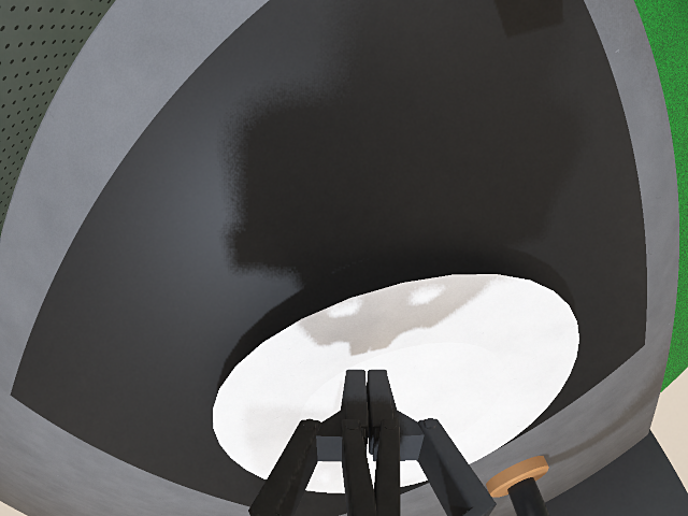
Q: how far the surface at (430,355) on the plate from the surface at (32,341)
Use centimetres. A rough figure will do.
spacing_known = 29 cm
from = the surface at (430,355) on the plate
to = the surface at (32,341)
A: It's 29 cm.
